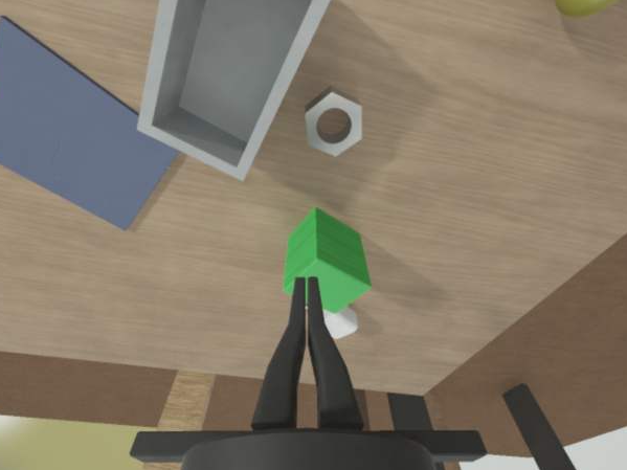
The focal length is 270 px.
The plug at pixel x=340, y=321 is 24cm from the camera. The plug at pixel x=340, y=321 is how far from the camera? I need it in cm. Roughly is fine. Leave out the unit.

24

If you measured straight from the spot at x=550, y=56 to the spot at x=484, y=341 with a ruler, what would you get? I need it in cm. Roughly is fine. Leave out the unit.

28

